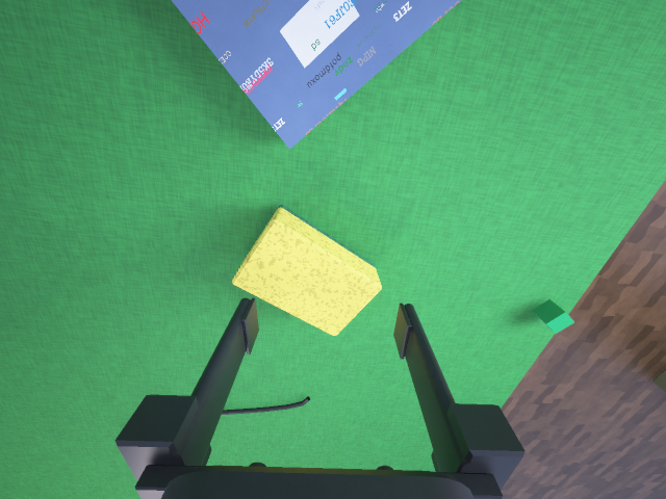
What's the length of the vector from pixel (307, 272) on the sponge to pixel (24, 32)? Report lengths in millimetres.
226mm
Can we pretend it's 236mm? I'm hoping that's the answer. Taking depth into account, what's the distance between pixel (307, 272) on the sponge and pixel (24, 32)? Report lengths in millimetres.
226mm
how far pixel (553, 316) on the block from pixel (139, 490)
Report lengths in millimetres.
319mm
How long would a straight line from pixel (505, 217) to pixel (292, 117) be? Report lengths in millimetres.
189mm
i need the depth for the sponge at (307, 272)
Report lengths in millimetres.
195mm
